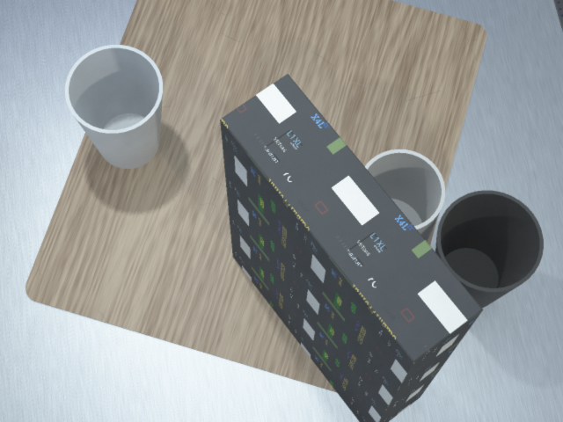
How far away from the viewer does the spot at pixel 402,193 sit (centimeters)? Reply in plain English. The camera is separated from the spot at pixel 402,193 by 100.7 centimetres.
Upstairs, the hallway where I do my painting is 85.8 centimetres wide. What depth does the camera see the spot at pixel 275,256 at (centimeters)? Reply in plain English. The spot at pixel 275,256 sits 83.9 centimetres from the camera.
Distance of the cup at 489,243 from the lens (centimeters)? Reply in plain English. In camera coordinates, the cup at 489,243 has a depth of 99 centimetres.
